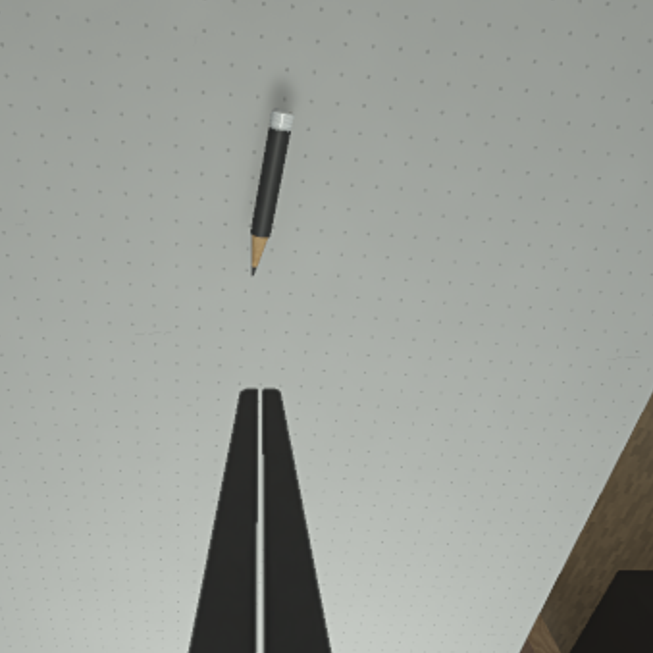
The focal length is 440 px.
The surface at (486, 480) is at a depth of 34.4 cm.
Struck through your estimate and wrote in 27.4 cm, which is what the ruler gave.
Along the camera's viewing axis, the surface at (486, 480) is 27.4 cm out.
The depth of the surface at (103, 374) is 20.2 cm.
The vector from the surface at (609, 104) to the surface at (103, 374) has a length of 24.4 cm.
